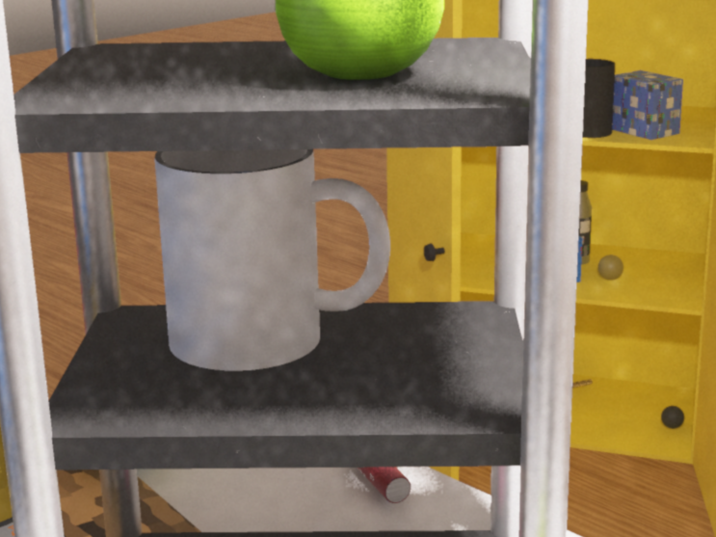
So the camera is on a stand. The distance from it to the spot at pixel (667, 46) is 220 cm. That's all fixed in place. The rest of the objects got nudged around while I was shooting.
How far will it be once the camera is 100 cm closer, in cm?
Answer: 120 cm
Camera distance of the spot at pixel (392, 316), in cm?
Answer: 68 cm
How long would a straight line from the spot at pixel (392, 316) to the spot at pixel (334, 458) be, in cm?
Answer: 13.6 cm
